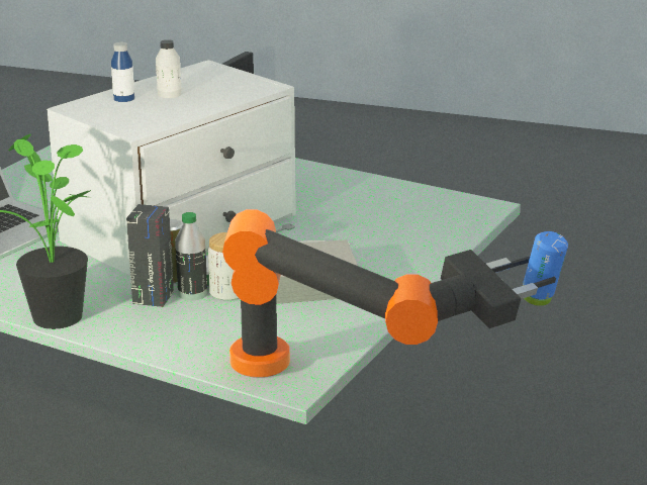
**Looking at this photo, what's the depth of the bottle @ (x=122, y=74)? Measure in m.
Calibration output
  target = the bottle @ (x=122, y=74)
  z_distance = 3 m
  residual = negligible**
3 m.

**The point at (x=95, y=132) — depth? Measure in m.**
2.89 m.

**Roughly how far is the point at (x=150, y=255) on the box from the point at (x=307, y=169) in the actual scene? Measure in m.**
0.82 m.

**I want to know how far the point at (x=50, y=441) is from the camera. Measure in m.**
3.85 m.

